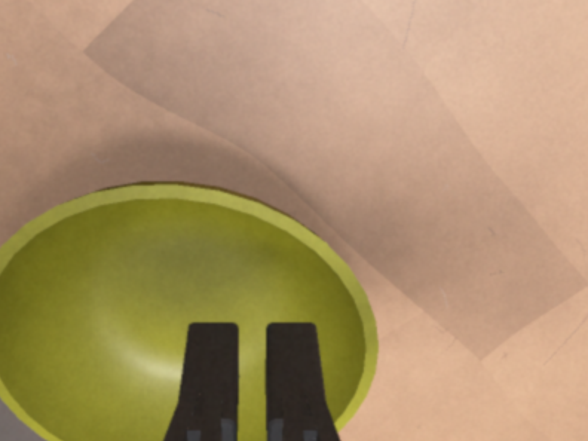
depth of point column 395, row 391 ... 19.1 cm
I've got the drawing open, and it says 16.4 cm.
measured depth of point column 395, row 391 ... 16.4 cm
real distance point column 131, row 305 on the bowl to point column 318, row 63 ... 7 cm
